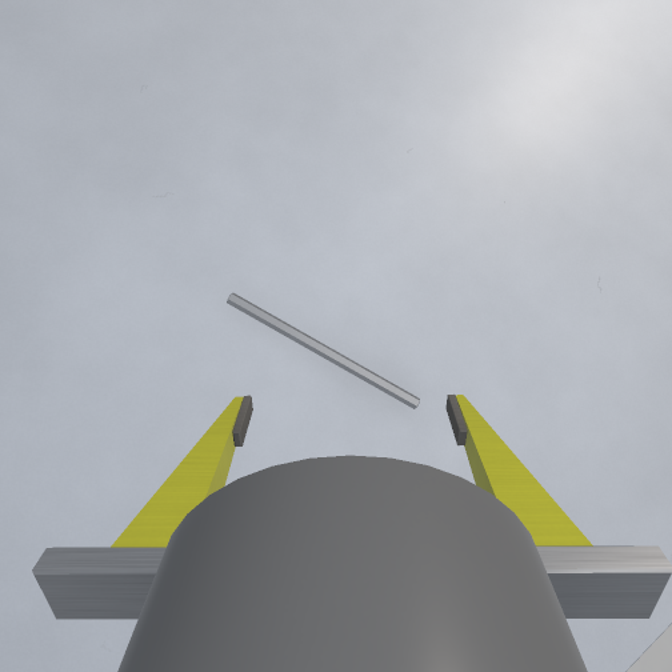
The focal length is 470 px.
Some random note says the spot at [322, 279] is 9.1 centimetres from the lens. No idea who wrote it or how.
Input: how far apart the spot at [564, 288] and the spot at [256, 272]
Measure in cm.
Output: roughly 13 centimetres
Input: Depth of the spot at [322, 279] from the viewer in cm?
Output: I'd say 18.5 centimetres.
